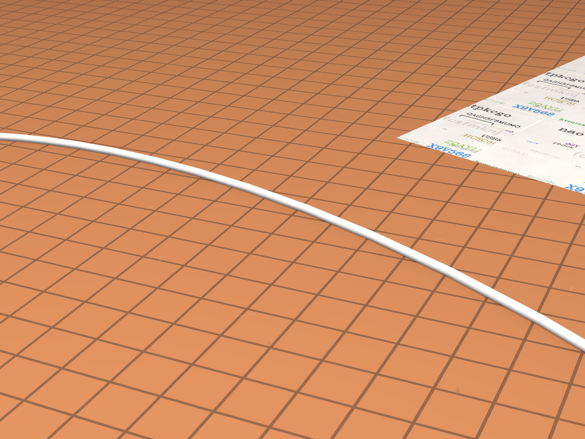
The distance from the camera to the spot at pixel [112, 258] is 17.6 in.
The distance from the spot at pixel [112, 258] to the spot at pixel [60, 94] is 9.9 in.
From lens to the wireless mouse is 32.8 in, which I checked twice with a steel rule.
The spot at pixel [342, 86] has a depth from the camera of 26 in.
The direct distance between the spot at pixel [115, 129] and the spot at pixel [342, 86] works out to 6.3 in.
